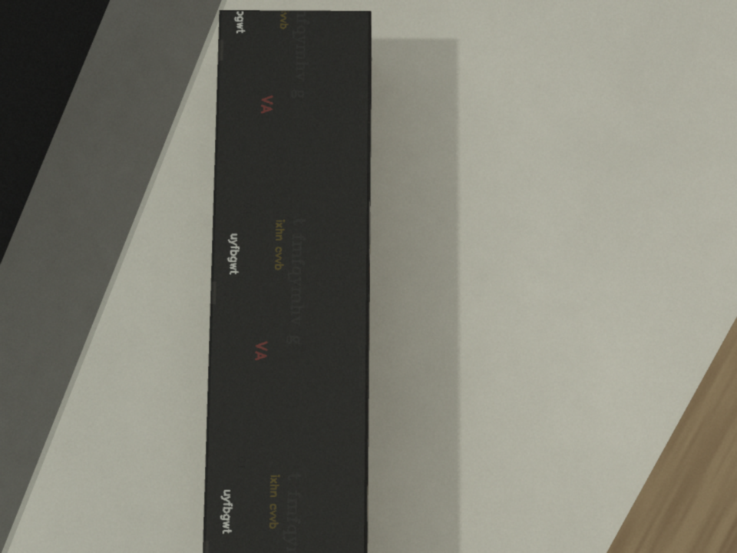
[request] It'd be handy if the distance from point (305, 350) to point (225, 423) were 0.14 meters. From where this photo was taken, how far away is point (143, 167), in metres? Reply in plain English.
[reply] The camera sees point (143, 167) at a depth of 1.322 meters.
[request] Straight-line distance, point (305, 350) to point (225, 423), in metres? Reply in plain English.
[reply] Measured point to point, point (305, 350) and point (225, 423) are 0.028 meters apart.
